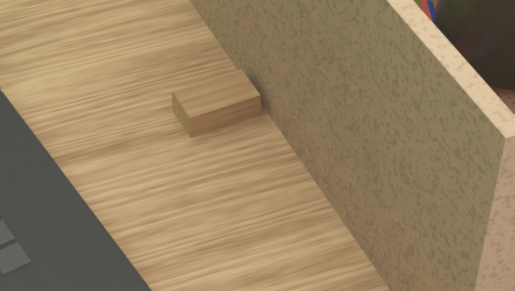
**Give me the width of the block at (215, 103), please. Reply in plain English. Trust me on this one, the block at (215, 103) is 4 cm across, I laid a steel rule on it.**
Width-wise, the block at (215, 103) comes in at 4 cm.

